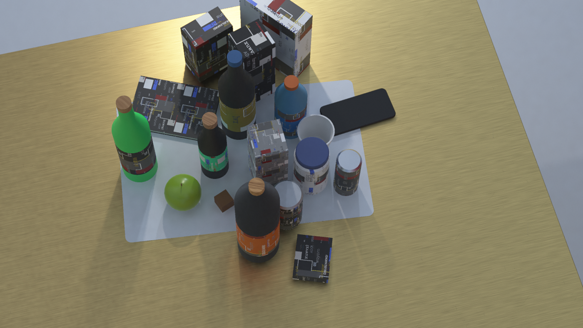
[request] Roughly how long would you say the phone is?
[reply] The span of the phone along its longest direction is 0.5 feet.
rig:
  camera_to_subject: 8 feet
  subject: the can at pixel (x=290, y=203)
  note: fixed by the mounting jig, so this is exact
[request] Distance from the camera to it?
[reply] The can at pixel (x=290, y=203) sits 8 feet from the camera.
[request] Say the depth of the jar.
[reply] The camera is separated from the jar by 8 feet.
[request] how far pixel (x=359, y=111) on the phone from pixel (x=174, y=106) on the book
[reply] The Euclidean distance from pixel (x=359, y=111) on the phone to pixel (x=174, y=106) on the book measures 1.4 feet.
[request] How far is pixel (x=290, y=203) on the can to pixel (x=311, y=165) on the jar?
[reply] From pixel (x=290, y=203) on the can to pixel (x=311, y=165) on the jar it is 0.3 feet.
